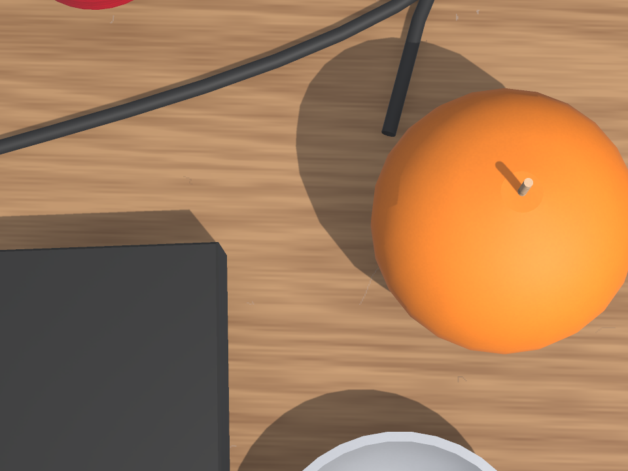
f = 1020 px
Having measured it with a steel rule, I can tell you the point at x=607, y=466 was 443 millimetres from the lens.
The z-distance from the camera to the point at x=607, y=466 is 443 millimetres.
